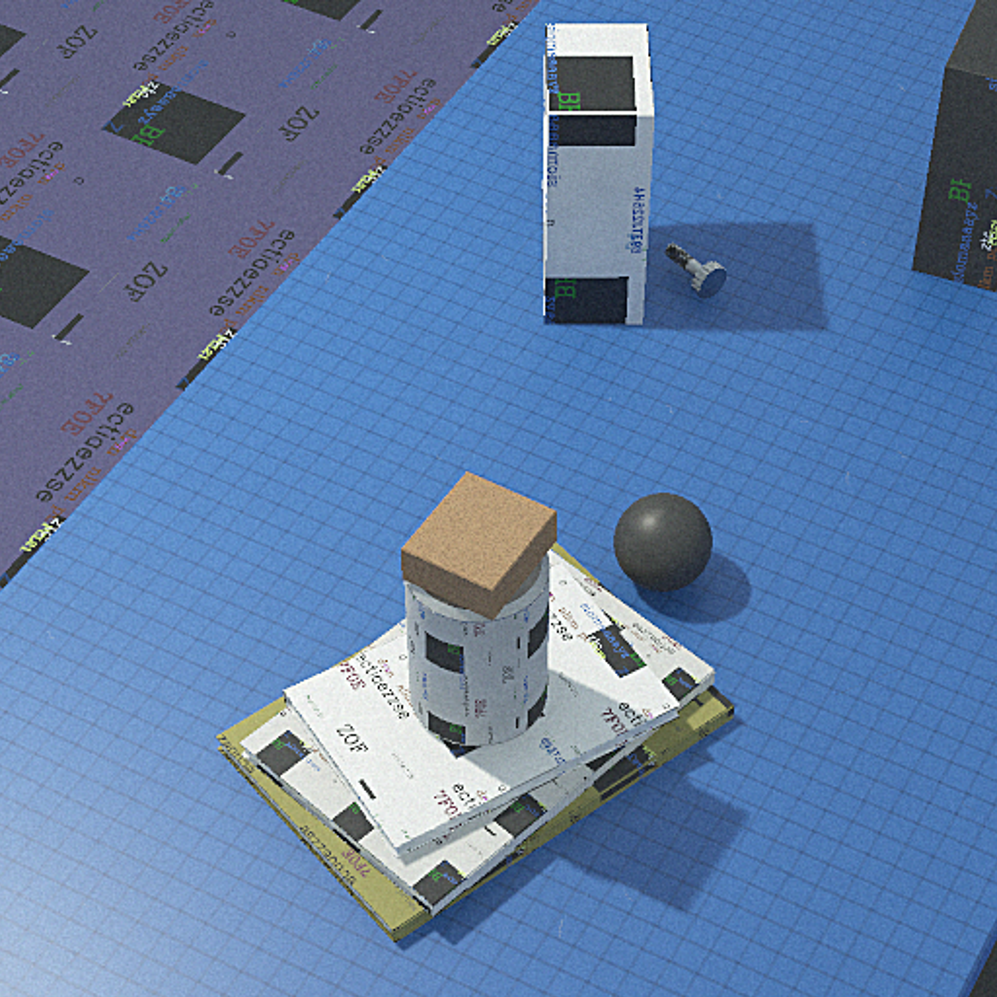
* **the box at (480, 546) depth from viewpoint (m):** 1.23
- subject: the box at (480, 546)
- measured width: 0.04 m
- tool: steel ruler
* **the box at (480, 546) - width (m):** 0.04
